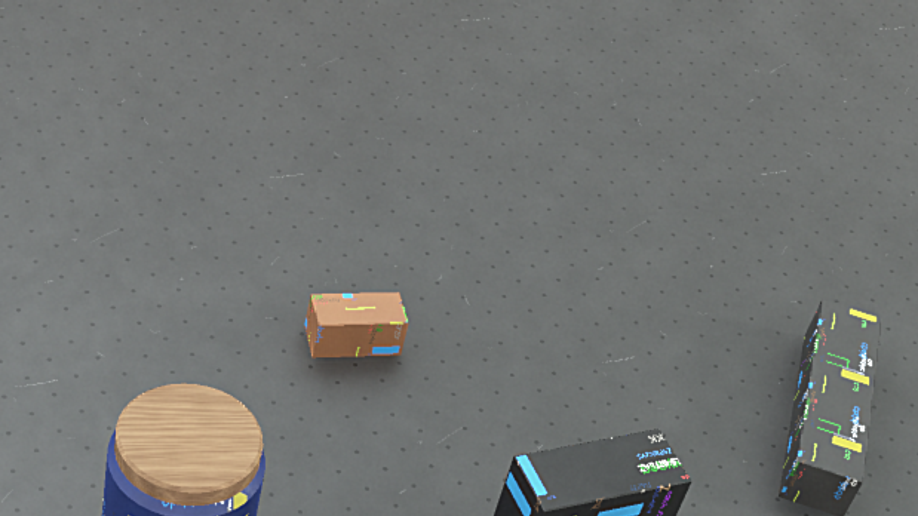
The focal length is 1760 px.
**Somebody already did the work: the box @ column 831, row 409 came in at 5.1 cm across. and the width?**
5.1 cm.

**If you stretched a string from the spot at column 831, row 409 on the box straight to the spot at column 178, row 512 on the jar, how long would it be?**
Approx. 48.3 cm.

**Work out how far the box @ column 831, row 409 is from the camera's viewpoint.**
Approx. 118.1 cm.

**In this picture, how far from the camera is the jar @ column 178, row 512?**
Approx. 91.1 cm.

